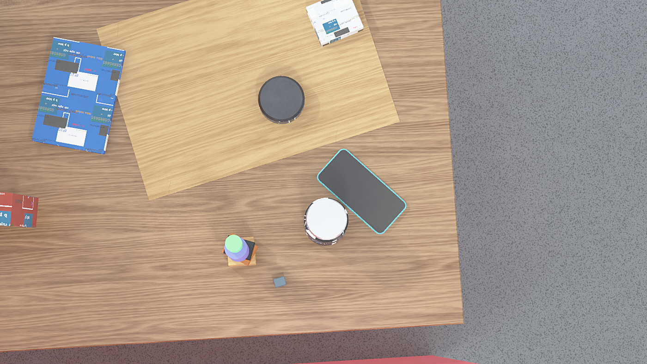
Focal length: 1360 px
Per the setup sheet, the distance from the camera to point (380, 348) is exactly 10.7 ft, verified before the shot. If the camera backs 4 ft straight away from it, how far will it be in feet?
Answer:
14.7
